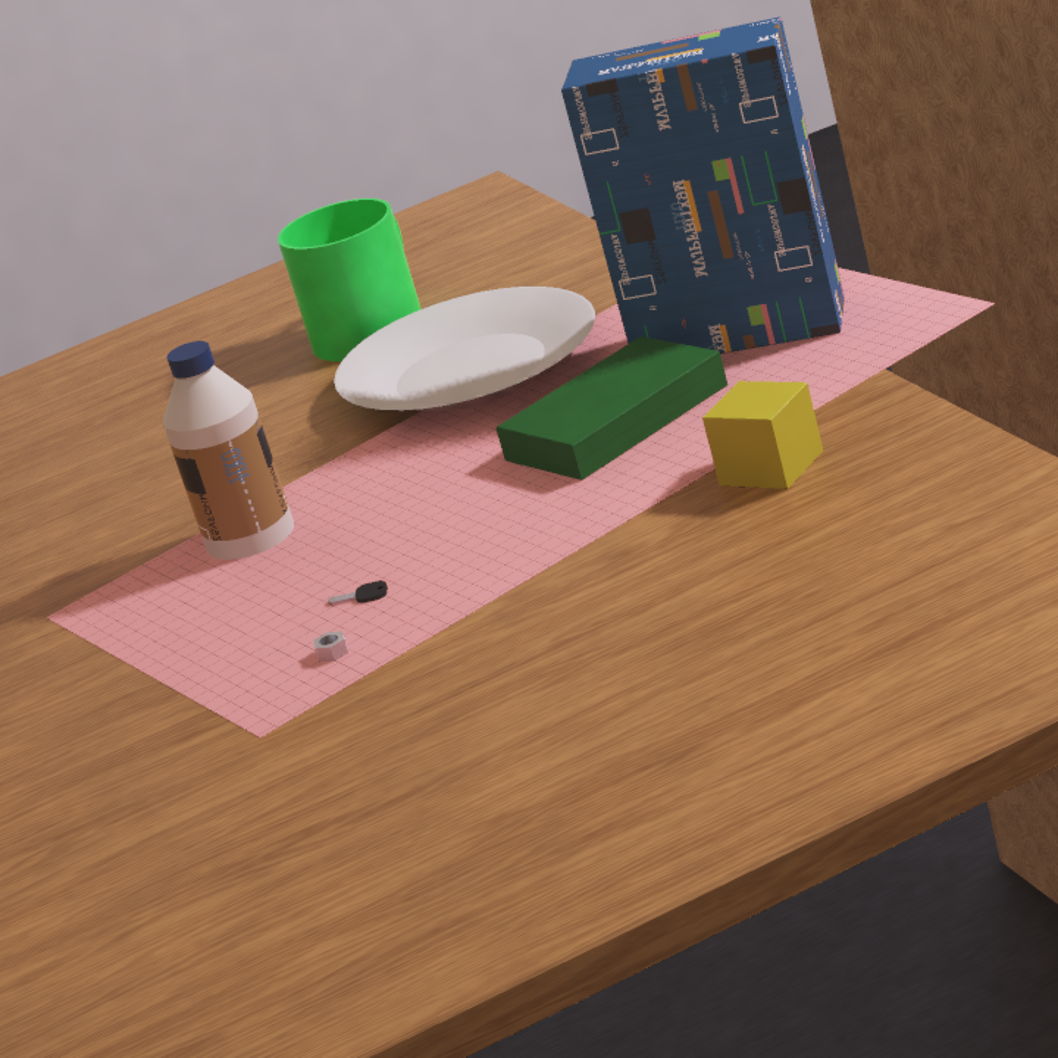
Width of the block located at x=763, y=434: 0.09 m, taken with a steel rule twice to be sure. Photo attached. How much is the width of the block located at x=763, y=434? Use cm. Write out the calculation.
Physical size ≈ 9.0 cm (your figure)
There's nothing to calculate: the width is 9.0 cm.
